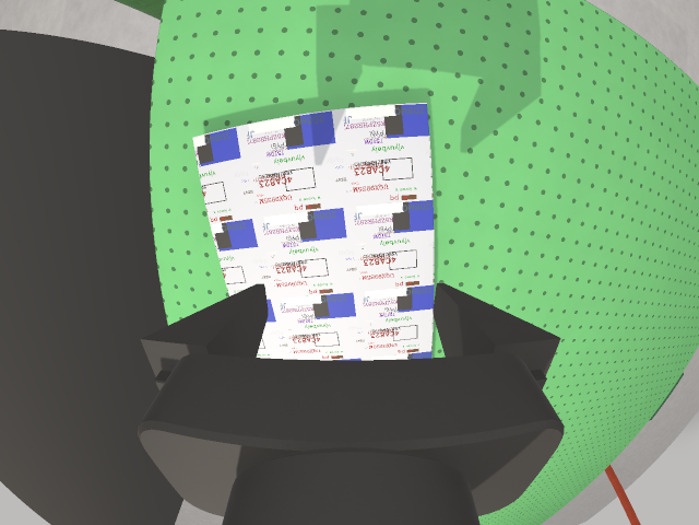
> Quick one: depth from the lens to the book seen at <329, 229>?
about 22.4 centimeters
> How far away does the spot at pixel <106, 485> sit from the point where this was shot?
about 46.9 centimeters
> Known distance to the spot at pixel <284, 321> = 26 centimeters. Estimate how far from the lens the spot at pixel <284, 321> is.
26 centimeters
